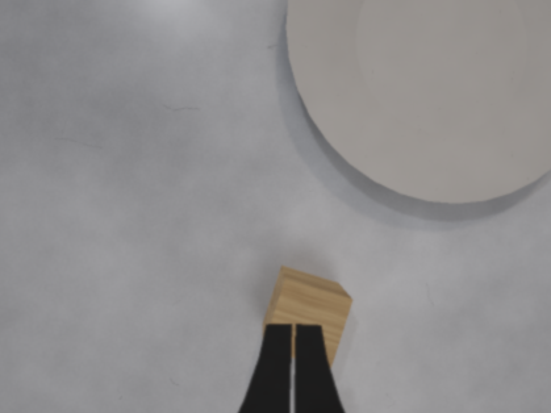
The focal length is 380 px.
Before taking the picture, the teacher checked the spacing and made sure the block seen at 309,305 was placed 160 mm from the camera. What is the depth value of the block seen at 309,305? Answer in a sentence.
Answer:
Seen from the camera, the block seen at 309,305 lies at a depth of 160 mm.
